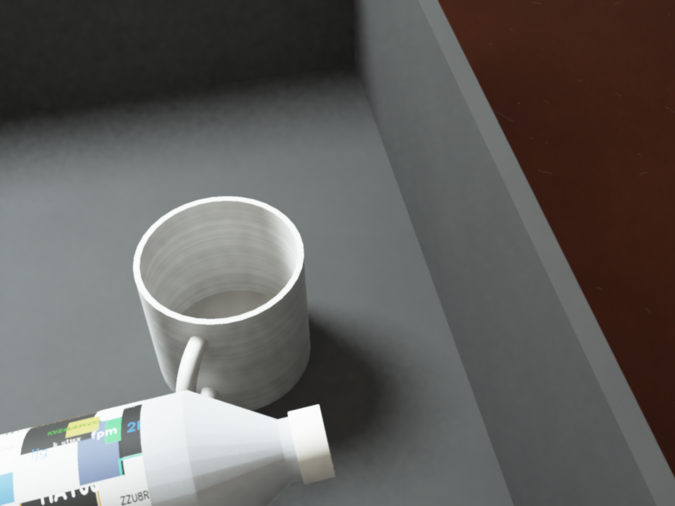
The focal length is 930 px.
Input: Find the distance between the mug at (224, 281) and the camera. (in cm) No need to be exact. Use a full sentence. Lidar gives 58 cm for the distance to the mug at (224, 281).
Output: Along the camera's viewing axis, the mug at (224, 281) is 58 cm out.
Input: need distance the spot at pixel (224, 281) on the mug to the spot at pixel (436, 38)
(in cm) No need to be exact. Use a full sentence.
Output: The Euclidean distance from the spot at pixel (224, 281) on the mug to the spot at pixel (436, 38) measures 20 cm.
